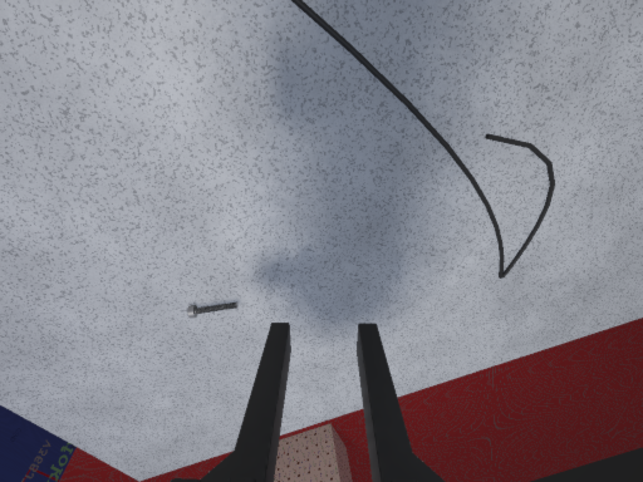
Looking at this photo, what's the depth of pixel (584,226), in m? ~0.24 m
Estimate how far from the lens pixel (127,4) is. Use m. ~0.132 m
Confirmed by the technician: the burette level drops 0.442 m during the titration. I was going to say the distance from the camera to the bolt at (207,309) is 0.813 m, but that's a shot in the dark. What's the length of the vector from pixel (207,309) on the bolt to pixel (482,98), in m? ~0.231 m
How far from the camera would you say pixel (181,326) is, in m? ~0.235 m
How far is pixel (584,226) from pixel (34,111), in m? ~0.373 m
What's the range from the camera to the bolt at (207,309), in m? ~0.222 m
